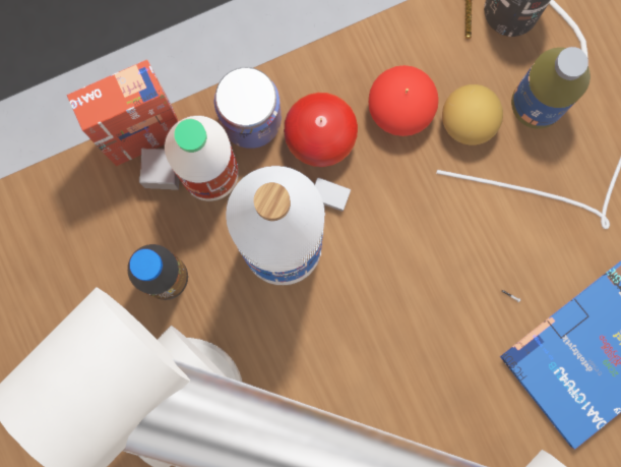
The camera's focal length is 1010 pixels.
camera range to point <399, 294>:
112.9 cm
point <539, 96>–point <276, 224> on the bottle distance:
35.8 cm
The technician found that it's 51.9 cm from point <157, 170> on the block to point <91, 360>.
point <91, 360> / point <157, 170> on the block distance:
51.9 cm
